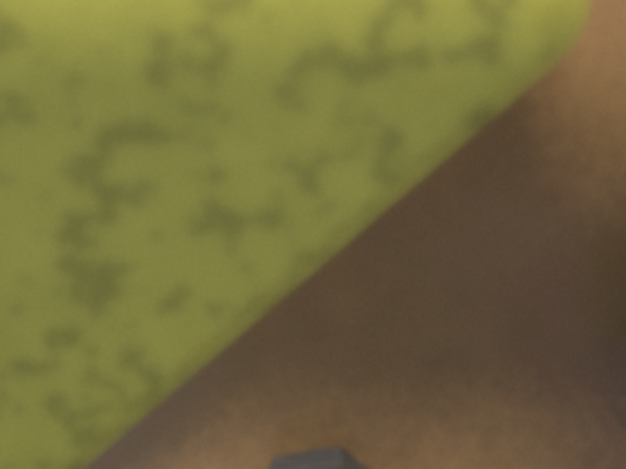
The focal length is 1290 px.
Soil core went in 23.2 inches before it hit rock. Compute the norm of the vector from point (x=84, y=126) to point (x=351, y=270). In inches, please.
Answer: 2.1 inches
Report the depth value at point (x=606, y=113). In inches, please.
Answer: 3.6 inches
